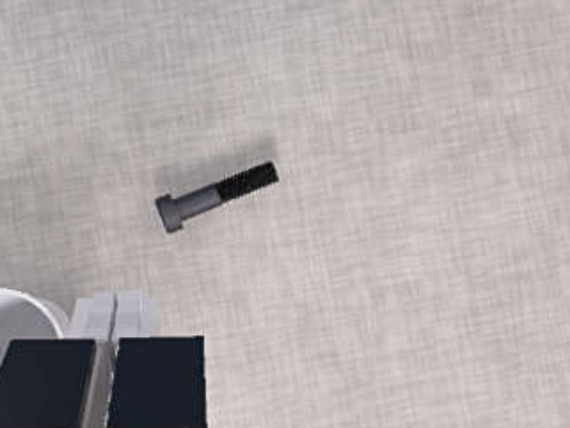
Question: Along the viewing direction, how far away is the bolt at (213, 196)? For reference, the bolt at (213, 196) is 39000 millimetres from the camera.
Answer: About 408 millimetres, going by the photo. Is 39000 millimetres a typo?

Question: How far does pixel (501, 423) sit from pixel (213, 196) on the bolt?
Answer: Approx. 310 millimetres

